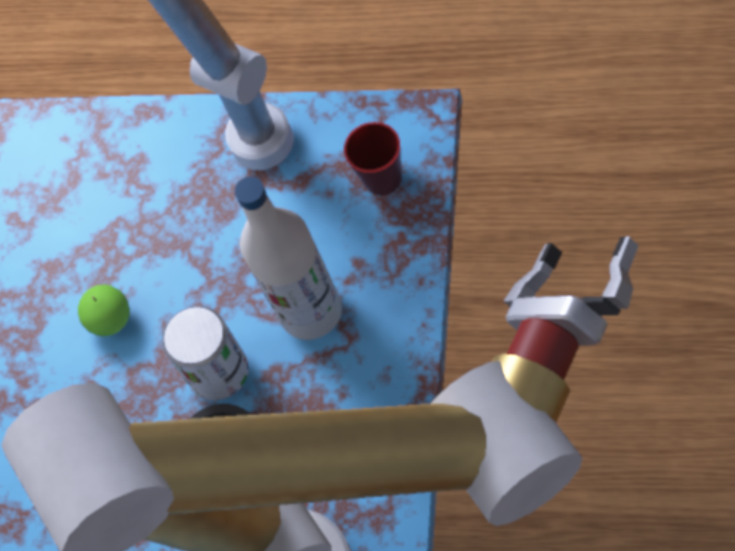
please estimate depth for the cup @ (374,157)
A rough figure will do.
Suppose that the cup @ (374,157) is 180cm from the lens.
180cm
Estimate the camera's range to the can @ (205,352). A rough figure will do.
164cm
